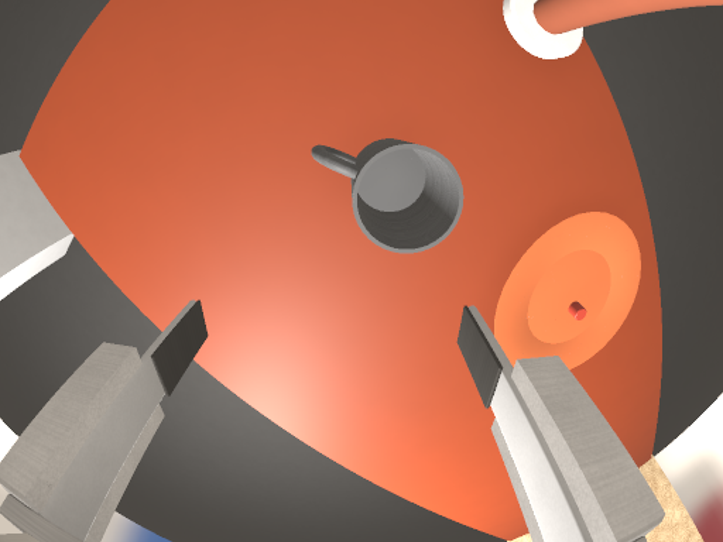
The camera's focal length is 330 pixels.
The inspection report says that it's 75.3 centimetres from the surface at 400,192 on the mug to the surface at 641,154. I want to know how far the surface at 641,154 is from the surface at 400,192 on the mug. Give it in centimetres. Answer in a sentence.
You said it's 75.3 centimetres.
